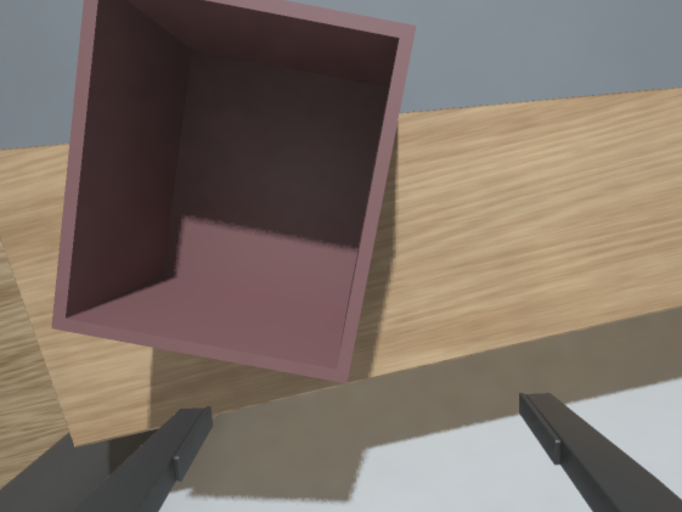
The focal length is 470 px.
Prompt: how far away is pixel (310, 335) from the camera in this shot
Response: 210 millimetres

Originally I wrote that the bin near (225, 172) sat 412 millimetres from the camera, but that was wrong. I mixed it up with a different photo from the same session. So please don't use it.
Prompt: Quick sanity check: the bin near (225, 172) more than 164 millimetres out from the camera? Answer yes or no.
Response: yes

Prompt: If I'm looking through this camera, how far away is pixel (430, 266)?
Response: 258 millimetres

